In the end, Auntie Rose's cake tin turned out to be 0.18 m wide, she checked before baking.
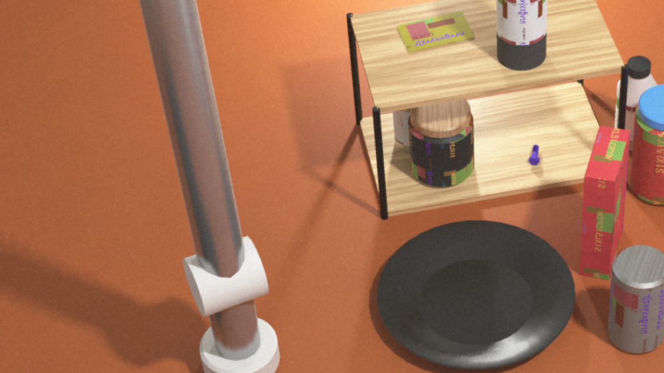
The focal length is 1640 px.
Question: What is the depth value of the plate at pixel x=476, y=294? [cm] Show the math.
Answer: Physical span ≈ 23.6 cm
Endpoints: (377, 294), (575, 294)
Span in the image = 575 - 377 = 198 px
Distance = focal length * physical span / span in the image = 1640 * 23.6 / 198 = 195.5 cm
